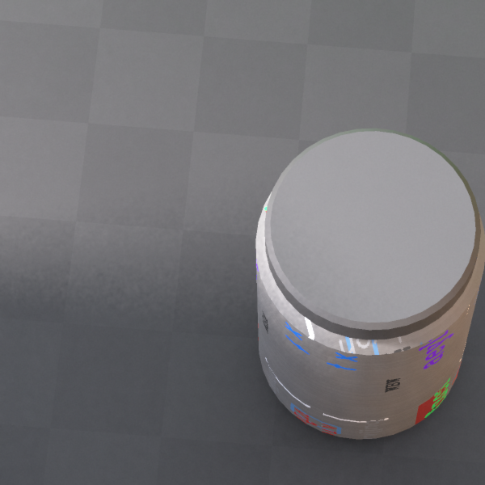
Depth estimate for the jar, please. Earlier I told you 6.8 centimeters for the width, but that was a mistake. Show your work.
Physical size ≈ 8.0 cm
Edges: (257, 286), (480, 280)
Size in pixels = √((480 - 257)² + (286 - 280)²) = 223 px
Focal length ≈ 2300 px
Distance = focal length · physical size / size in pixels = 2300 · 8.0 / 223 = 82.5 cm
